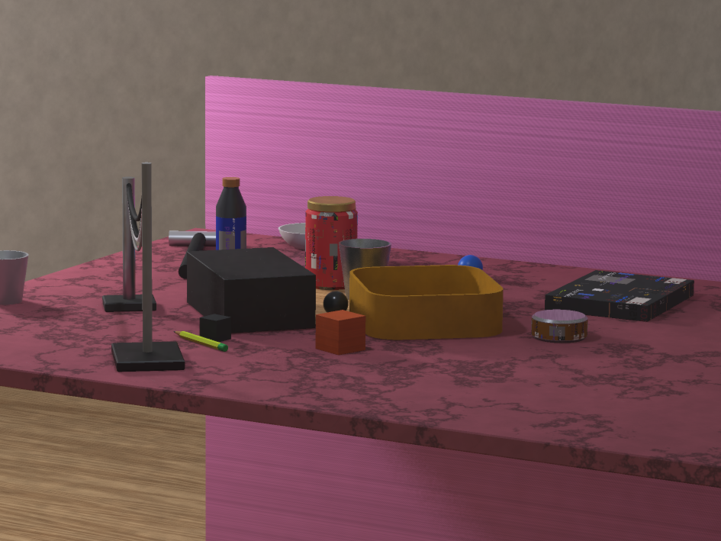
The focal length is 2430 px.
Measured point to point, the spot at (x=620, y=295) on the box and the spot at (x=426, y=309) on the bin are 0.38 m apart.
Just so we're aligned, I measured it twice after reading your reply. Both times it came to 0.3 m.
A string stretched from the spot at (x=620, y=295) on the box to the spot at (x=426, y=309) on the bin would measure 0.3 m.
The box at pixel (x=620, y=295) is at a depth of 3.03 m.
